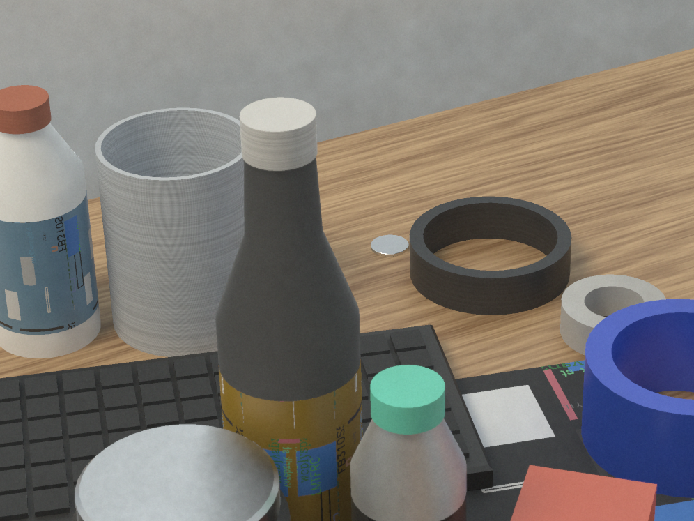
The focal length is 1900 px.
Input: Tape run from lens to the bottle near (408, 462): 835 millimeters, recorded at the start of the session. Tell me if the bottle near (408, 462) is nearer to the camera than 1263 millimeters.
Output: yep
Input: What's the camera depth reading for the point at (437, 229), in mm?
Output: 1210 millimeters
